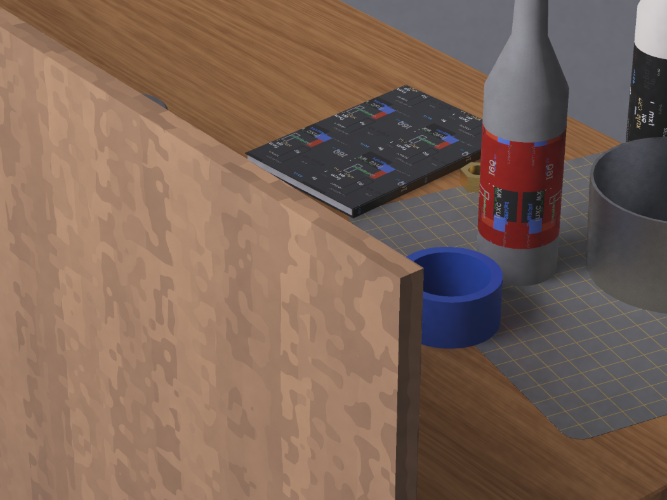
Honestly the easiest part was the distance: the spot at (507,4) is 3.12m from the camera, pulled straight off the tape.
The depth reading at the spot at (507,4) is 3.12m.
